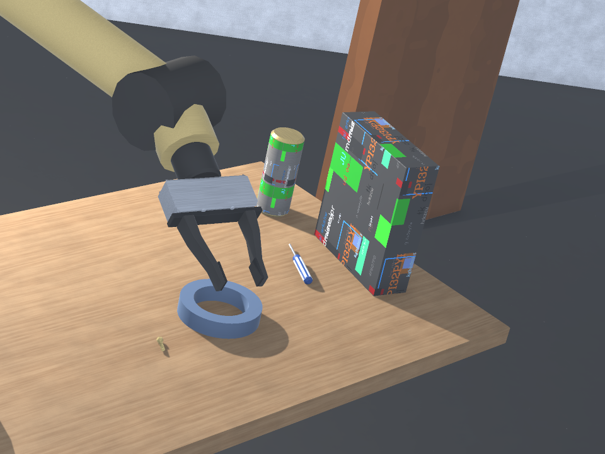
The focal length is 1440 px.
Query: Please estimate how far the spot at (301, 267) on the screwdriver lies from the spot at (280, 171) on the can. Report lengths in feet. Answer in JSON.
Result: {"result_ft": 0.6}
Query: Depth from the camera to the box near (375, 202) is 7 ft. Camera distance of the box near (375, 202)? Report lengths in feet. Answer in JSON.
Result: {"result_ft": 7}
